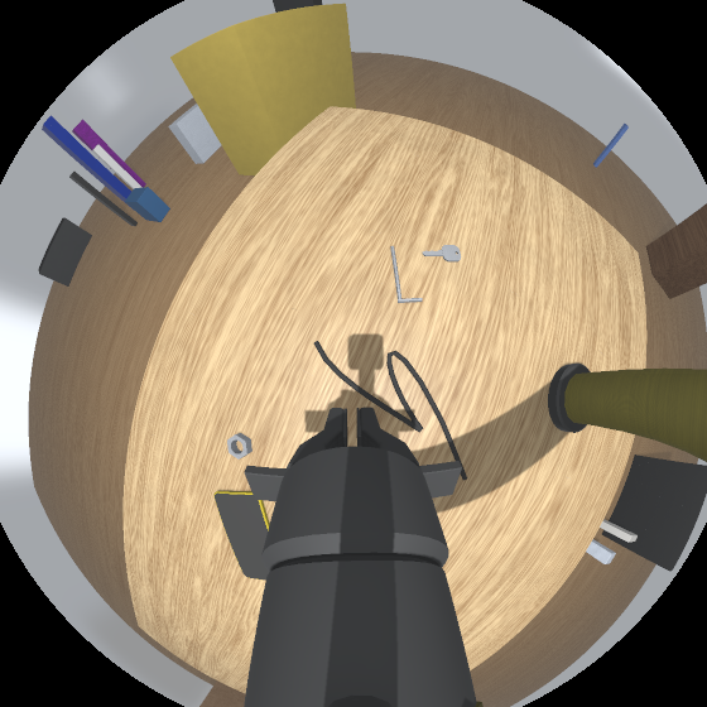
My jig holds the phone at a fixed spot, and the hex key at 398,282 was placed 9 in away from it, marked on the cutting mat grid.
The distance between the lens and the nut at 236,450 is 8 in.
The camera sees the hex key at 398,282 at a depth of 9 in.
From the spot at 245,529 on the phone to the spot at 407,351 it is 10 in.
